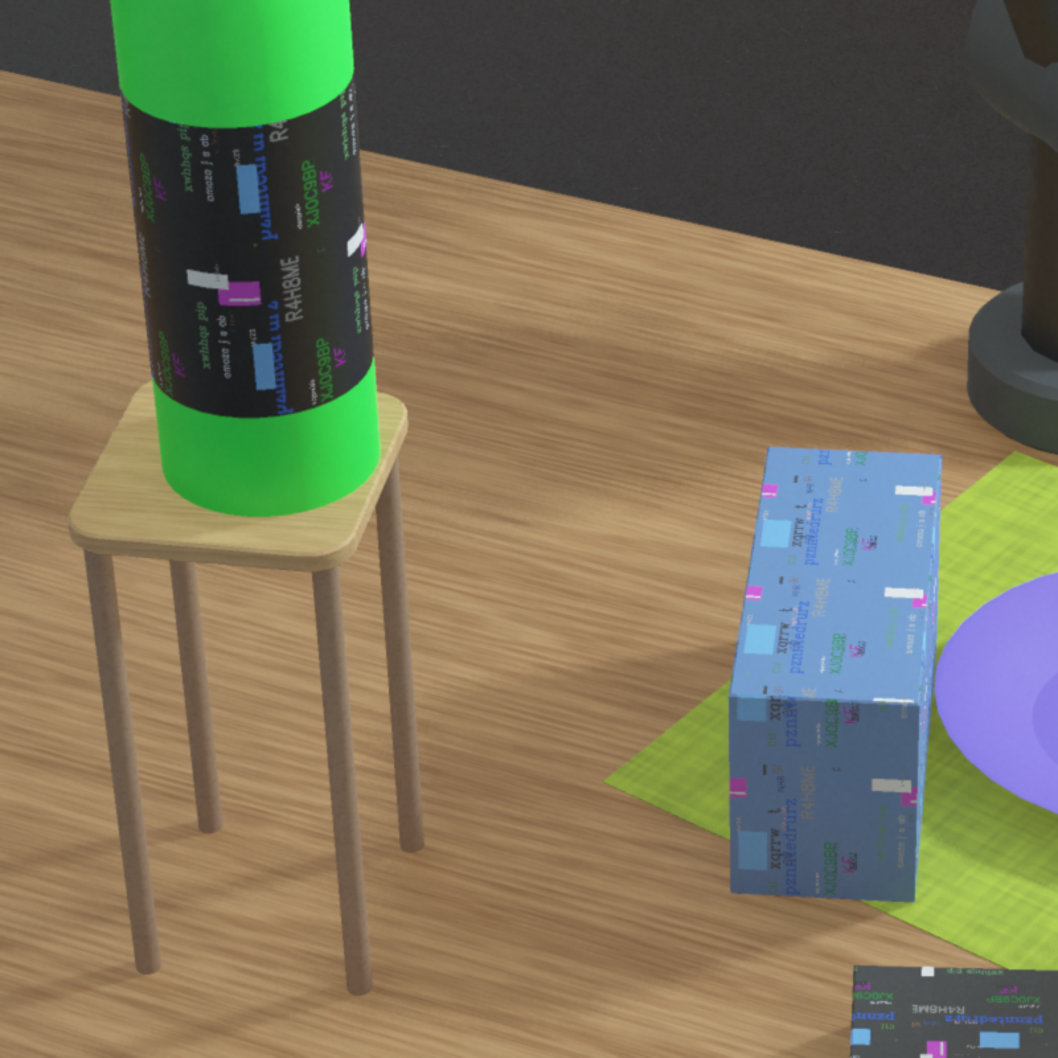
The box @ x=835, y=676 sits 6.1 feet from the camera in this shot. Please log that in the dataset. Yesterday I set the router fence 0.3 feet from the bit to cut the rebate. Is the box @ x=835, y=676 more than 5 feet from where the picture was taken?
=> Yes
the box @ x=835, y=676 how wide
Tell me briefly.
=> 0.3 feet wide.
